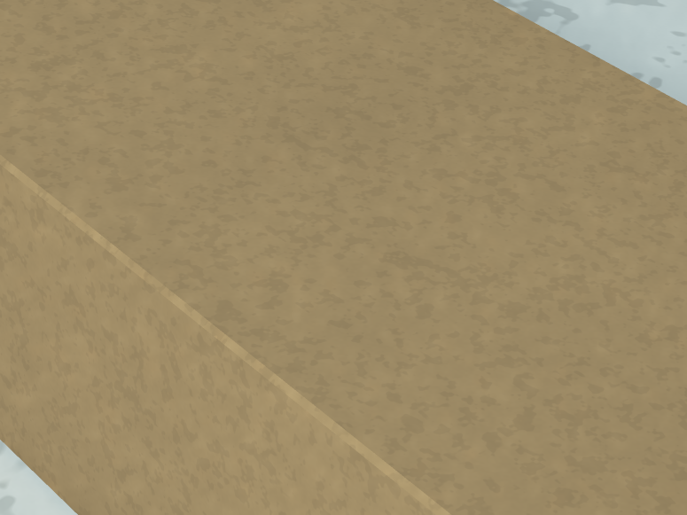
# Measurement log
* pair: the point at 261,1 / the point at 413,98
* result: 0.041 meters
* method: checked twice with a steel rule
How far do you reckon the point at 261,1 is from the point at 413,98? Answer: 0.041 meters
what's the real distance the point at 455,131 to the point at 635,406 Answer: 0.071 meters
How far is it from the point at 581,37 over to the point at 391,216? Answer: 0.192 meters
